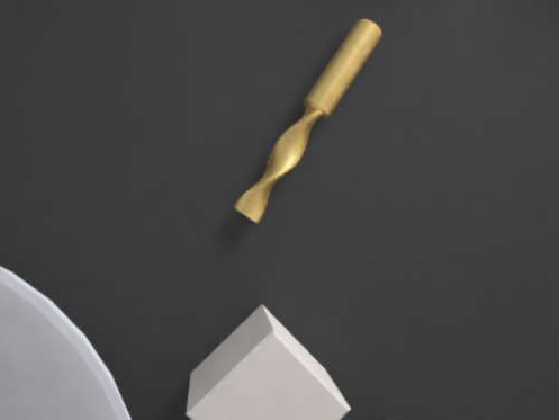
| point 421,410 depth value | 22.4cm. |
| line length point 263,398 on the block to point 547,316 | 13.4cm. |
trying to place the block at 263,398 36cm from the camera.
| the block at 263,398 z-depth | 17.1cm. |
